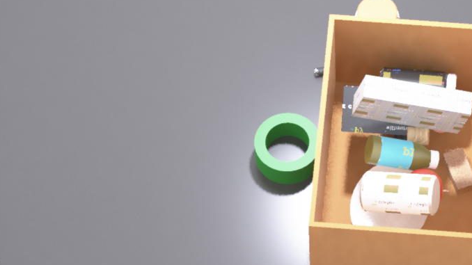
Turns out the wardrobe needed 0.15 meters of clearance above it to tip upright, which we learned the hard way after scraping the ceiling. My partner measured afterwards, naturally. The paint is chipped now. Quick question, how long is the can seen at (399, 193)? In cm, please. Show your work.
Depth ≈ 525.3 cm
Opposite edges: (359, 191), (439, 195)
Apparent size = sqrt((439 - 359)^2 + (195 - 191)^2) = 80 px
Focal length ≈ 3200 px
Real size = depth * apparent size / focal length = 525.3 * 80 / 3200 = 13.1 cm
